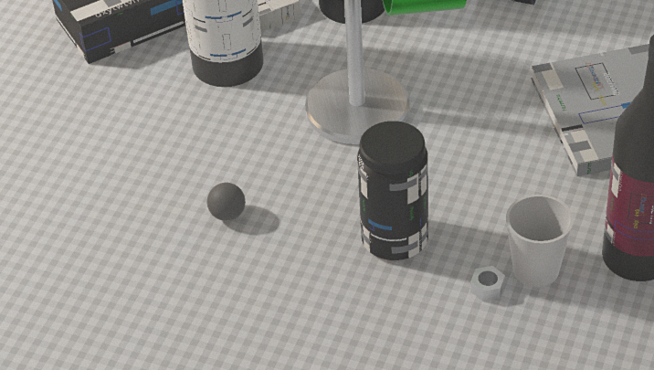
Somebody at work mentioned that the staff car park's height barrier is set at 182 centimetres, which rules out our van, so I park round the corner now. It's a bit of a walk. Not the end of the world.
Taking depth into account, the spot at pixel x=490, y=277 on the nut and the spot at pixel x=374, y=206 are 15 centimetres apart.
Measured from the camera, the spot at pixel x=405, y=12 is 167 centimetres away.
